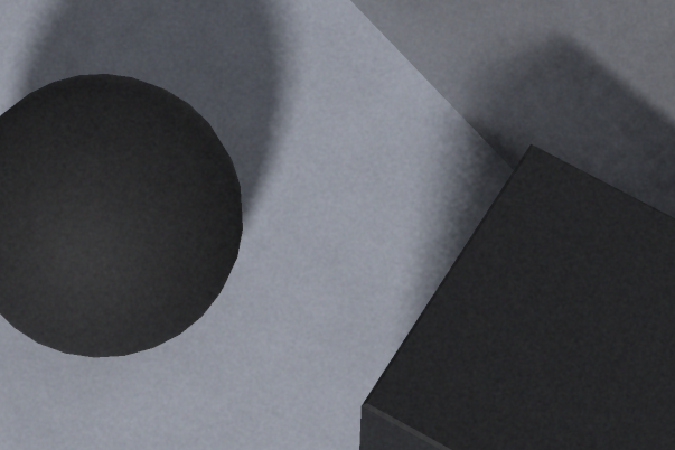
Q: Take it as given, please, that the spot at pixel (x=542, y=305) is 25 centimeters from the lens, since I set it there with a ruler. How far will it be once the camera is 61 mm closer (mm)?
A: That would be 189 mm.
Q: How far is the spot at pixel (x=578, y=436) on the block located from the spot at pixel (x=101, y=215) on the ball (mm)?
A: I get 58 mm.
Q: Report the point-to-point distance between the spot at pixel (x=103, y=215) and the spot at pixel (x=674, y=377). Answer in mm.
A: I get 62 mm.
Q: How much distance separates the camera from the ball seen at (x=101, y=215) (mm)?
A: It's 276 mm away.
